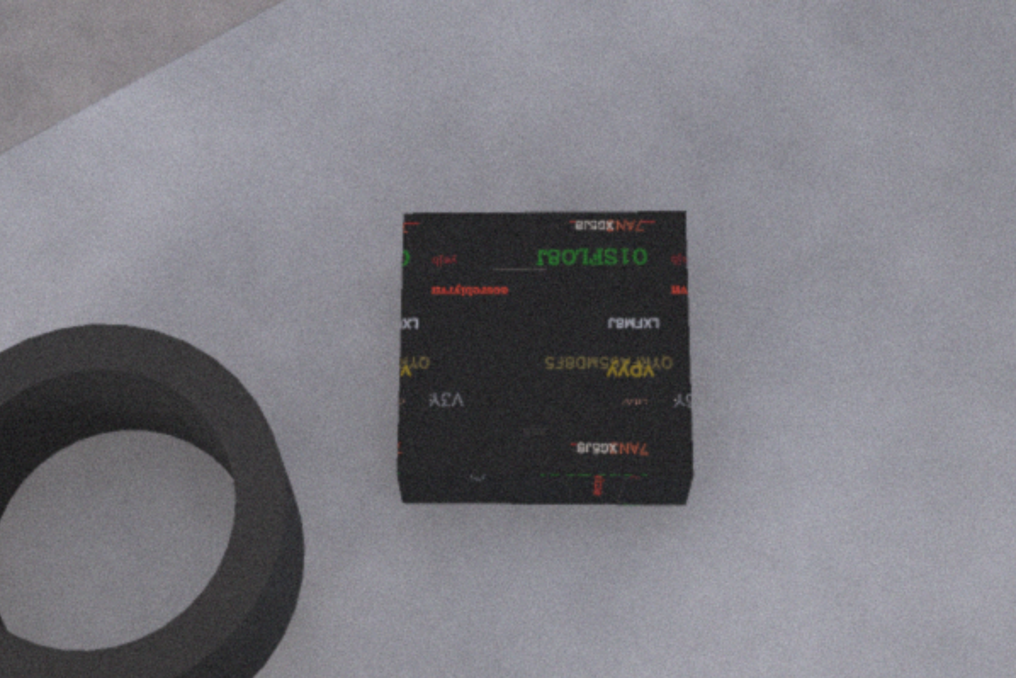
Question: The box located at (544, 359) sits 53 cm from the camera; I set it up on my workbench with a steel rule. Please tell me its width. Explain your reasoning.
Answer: Depth = 53.0 cm (given)
Endpoints: (400, 358), (688, 358)
Size in the image = 688 − 400 = 288 px
Focal length ≈ 1970 px
Physical size = depth × size in the image / focal length = 53.0 × 288 / 1970 = 7.7 cm
